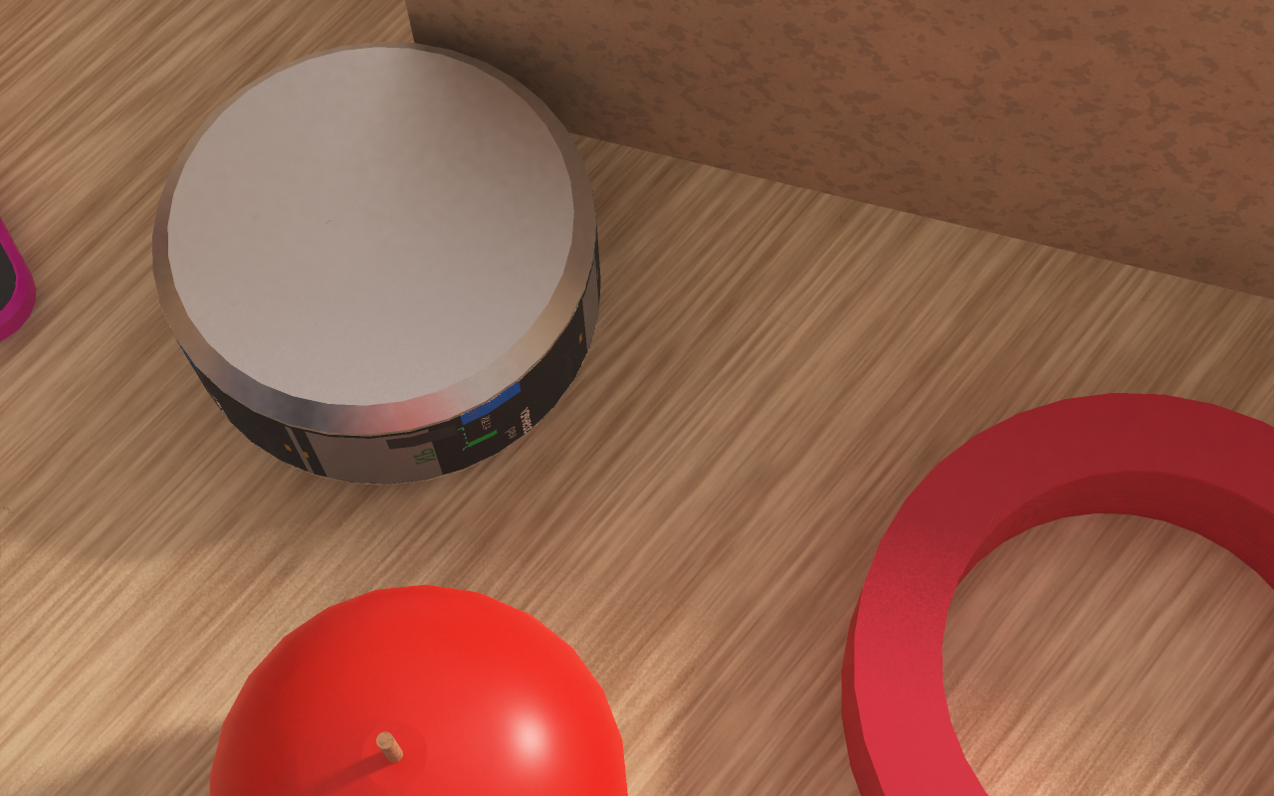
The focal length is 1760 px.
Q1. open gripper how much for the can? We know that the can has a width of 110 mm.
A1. 110 mm

